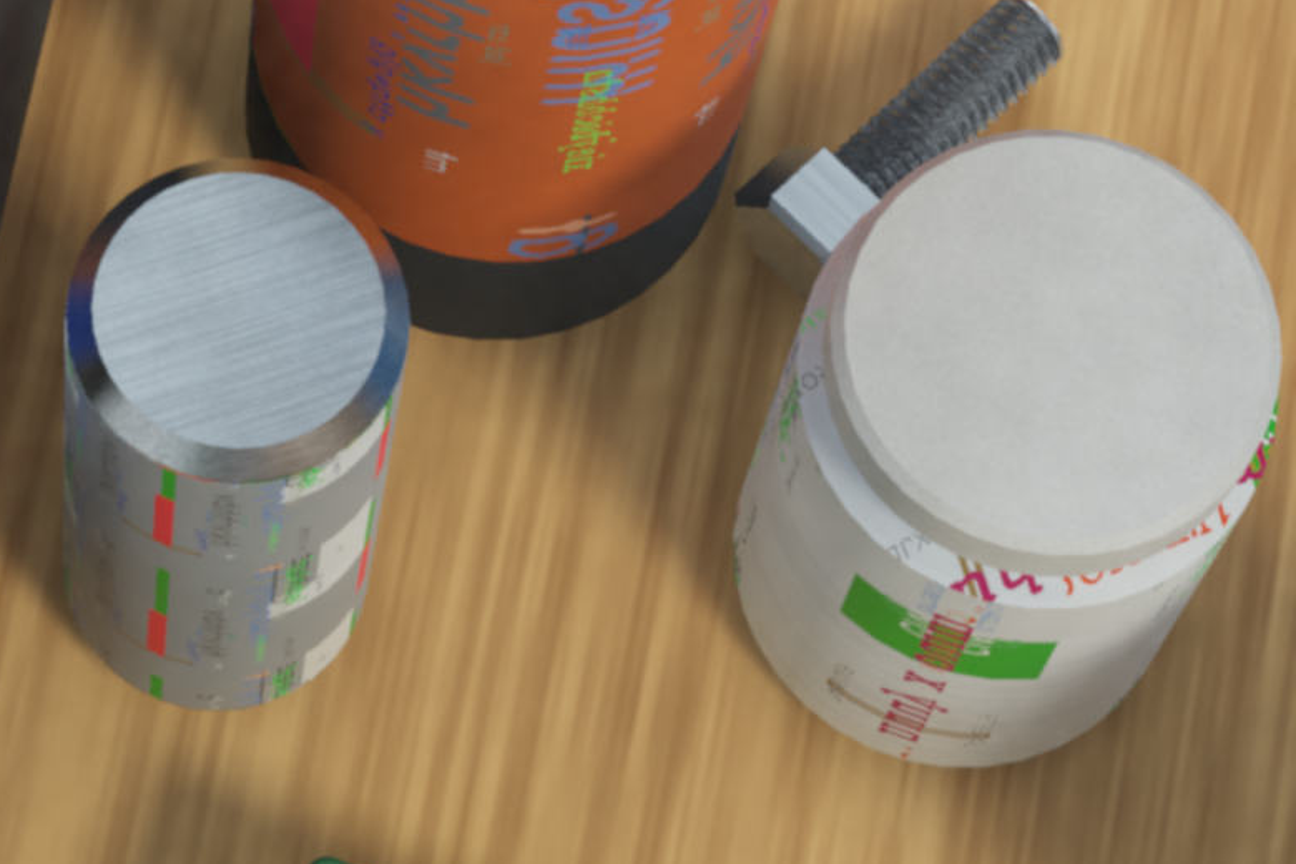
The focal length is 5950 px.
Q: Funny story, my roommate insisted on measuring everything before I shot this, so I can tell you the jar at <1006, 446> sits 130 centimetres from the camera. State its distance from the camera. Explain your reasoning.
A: Distance from the camera ≈ 130.0 cm (given)
Answer: 130.0 cm
